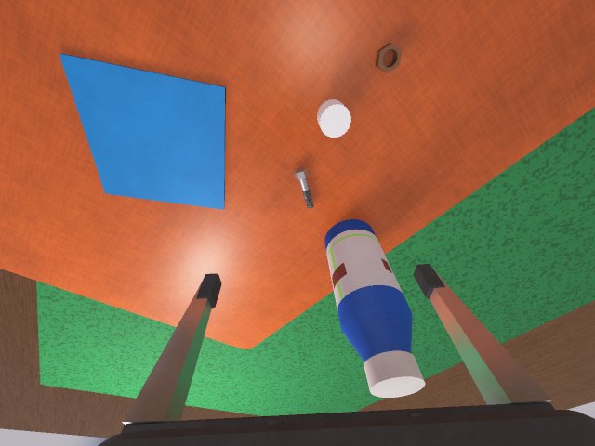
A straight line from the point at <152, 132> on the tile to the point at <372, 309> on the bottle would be 7.4 inches long.
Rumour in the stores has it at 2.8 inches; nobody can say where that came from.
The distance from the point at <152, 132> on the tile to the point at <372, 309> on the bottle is 7.4 inches.
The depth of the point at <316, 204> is 8.2 inches.
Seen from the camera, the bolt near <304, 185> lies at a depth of 7.4 inches.
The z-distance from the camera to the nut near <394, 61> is 5.6 inches.
